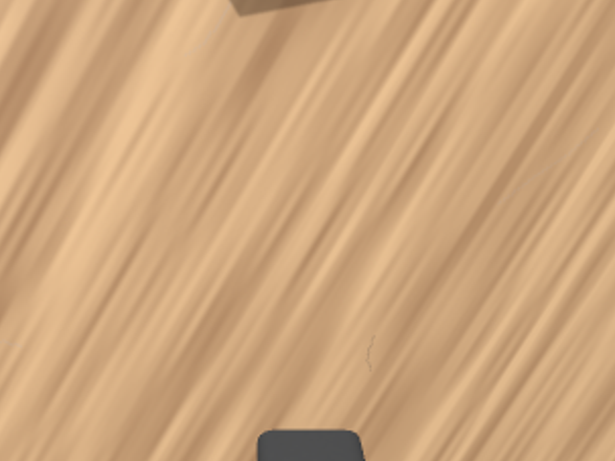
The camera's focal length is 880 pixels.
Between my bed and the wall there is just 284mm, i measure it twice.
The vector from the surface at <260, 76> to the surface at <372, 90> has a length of 20mm.
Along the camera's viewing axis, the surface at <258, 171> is 157mm out.
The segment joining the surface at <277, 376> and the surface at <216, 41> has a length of 62mm.
